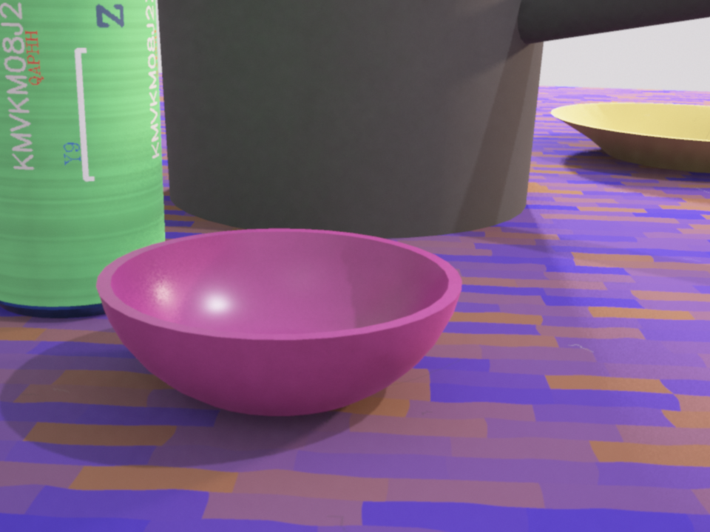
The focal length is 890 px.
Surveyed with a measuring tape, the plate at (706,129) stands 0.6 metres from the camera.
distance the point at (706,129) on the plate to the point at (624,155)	0.12 metres
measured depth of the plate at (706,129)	0.6 metres
